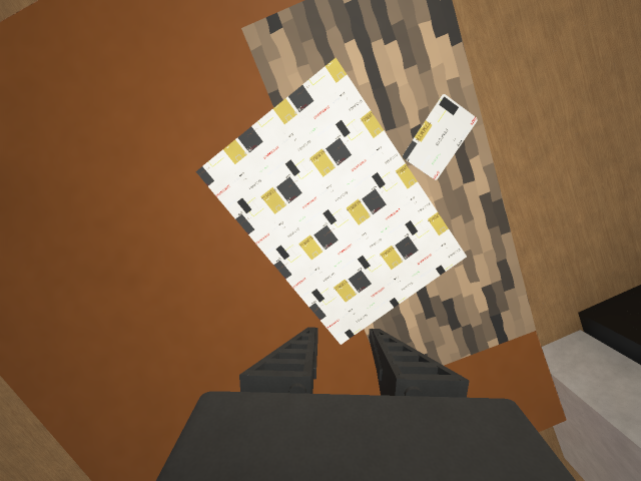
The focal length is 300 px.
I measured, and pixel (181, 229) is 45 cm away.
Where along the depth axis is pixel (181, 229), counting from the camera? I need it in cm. 45 cm
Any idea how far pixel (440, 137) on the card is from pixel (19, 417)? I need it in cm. 236 cm
